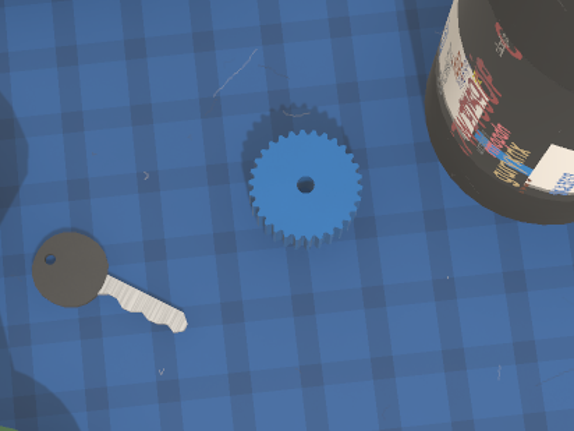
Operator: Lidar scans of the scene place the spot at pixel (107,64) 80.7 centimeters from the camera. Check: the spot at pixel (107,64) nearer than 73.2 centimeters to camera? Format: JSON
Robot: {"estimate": false}
